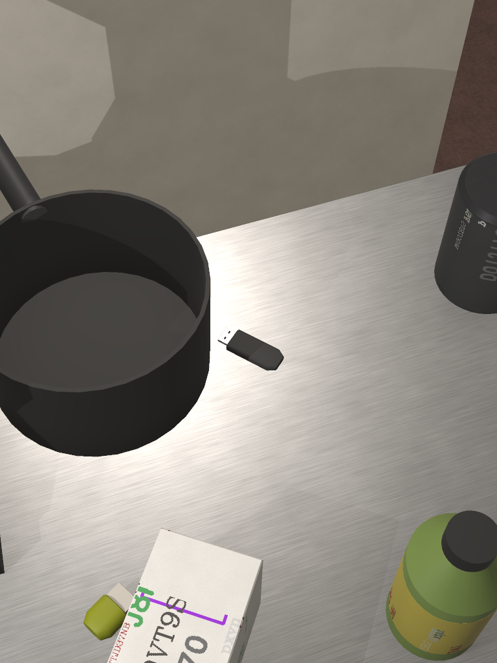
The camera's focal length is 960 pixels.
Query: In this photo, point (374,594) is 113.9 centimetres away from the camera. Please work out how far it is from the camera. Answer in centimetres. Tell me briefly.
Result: In camera coordinates, point (374,594) has a depth of 113.9 centimetres.
